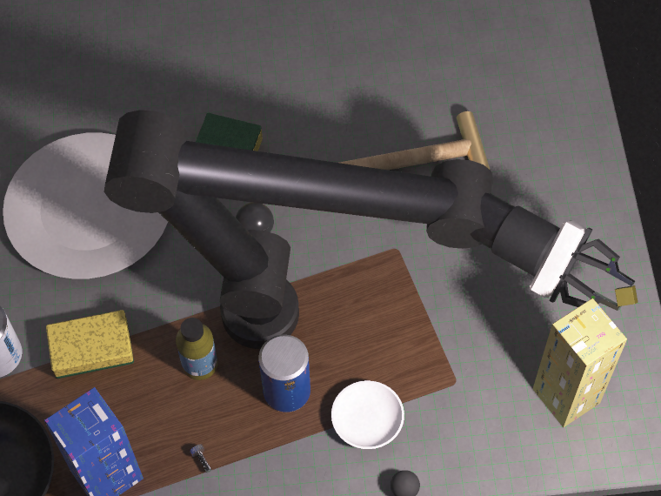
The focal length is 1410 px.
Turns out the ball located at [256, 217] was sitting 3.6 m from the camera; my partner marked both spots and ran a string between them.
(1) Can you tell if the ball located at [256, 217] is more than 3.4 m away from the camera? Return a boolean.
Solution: true
